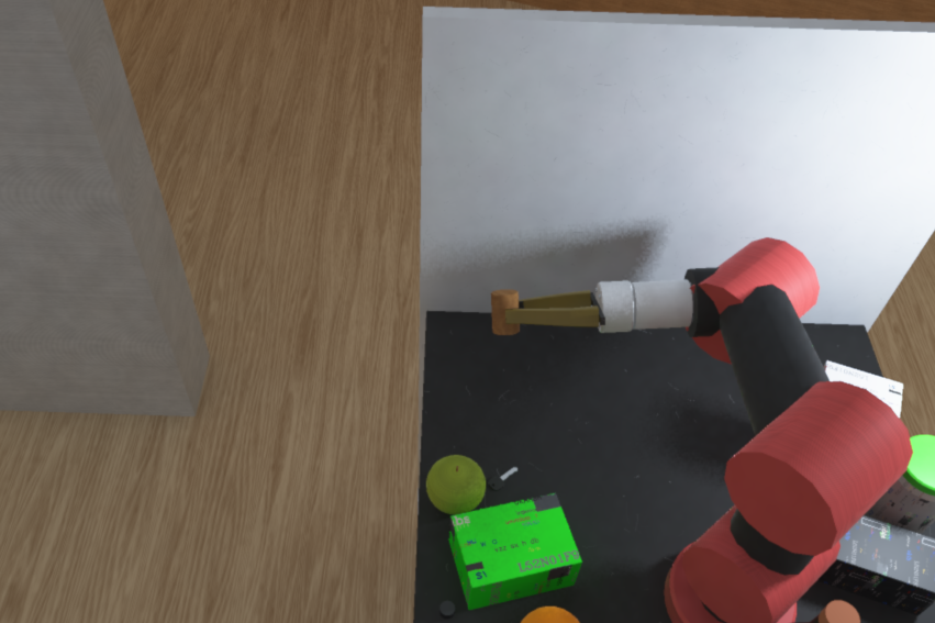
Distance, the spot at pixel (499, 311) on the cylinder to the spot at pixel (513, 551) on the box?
They're about 28.4 cm apart.
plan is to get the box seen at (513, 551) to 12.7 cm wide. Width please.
About 13.7 cm.
